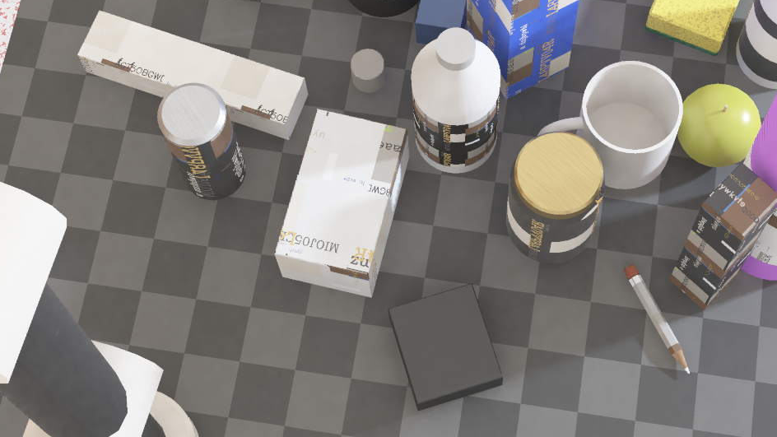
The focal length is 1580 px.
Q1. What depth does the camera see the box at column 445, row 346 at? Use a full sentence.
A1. The distance between the lens and the box at column 445, row 346 is 1.25 m.

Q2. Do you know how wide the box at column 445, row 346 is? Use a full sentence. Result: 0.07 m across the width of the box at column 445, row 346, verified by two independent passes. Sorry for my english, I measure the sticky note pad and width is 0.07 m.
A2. For the box at column 445, row 346, the width is 0.07 m.

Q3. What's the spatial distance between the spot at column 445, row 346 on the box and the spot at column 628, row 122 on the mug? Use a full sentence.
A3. The vector from the spot at column 445, row 346 on the box to the spot at column 628, row 122 on the mug has a length of 0.25 m.

